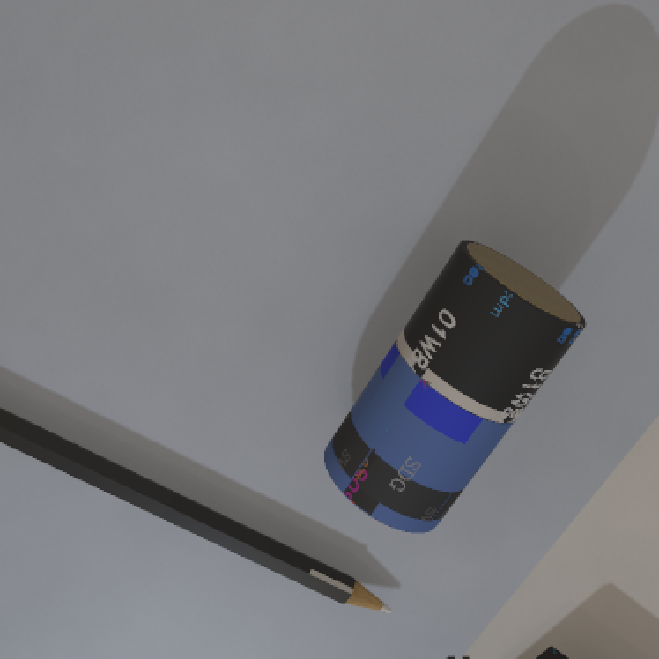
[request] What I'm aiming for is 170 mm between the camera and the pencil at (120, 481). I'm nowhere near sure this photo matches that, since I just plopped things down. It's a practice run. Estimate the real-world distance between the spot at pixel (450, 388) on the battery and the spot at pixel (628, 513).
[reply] About 83 mm, straight-line.
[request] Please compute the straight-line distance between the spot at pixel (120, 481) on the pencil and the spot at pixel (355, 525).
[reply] approx 63 mm
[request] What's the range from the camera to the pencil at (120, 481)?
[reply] Roughly 220 mm from the viewpoint.
